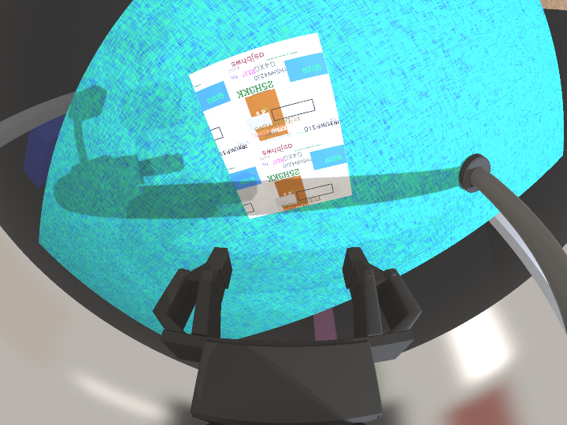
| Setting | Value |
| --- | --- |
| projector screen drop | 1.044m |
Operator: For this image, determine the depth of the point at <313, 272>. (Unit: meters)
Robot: roughly 0.562m
